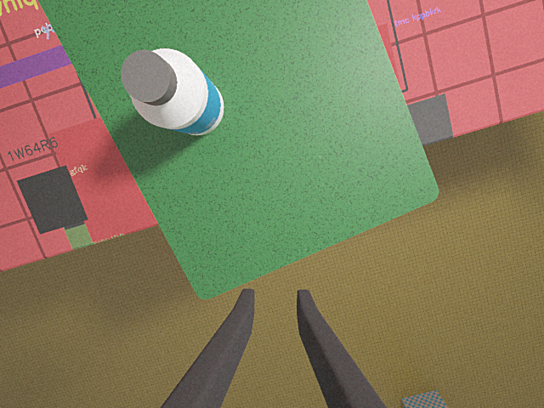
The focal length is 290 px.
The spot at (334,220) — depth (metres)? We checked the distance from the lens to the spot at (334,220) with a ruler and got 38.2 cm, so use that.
0.382 m

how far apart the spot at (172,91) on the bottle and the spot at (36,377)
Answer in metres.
2.233 m

